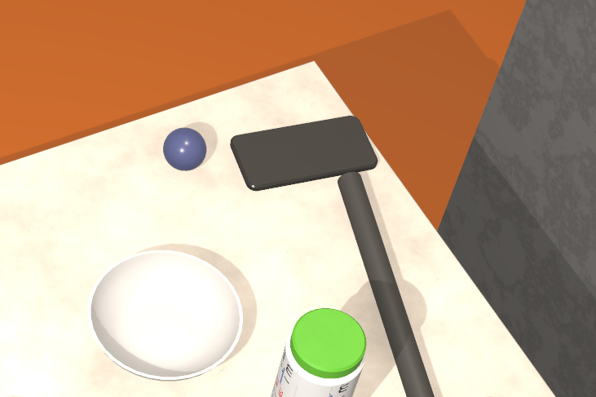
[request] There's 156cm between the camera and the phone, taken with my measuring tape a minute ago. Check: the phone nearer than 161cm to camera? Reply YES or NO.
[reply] YES
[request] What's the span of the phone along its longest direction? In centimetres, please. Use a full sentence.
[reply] The true length of the phone, not its pixel size, is 13cm.
